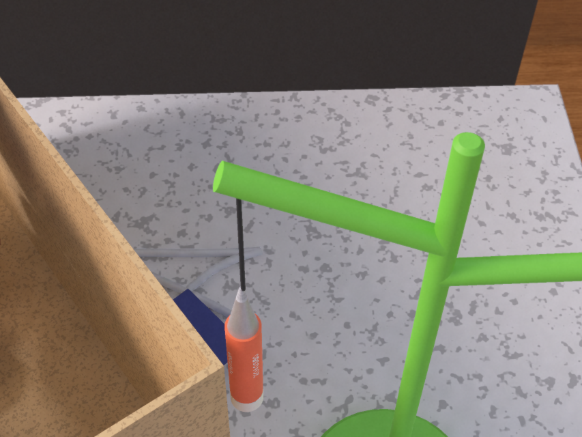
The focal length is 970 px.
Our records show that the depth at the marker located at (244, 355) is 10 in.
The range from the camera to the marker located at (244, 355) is 10 in.
